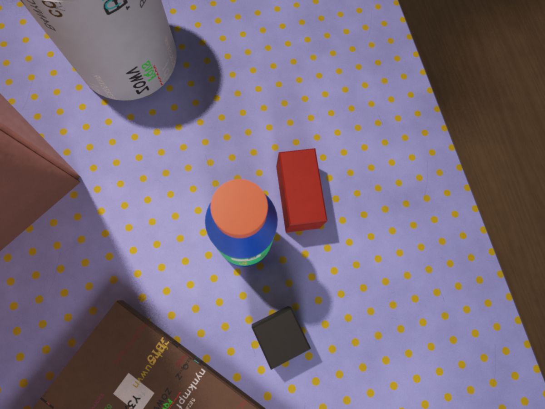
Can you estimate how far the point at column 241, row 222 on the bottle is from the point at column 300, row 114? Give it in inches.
About 7.4 in
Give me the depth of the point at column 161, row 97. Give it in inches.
About 14.2 in
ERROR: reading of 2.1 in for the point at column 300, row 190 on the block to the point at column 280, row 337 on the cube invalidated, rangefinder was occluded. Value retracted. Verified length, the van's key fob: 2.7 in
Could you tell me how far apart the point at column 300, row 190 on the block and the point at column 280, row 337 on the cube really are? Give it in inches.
About 4.4 in
